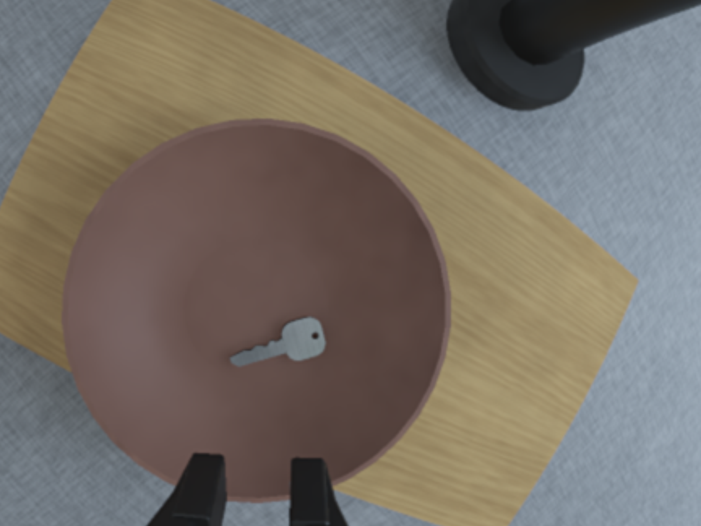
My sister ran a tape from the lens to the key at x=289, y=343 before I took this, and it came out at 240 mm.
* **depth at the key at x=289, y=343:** 240 mm.
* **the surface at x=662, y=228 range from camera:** 313 mm.
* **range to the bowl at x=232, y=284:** 235 mm.
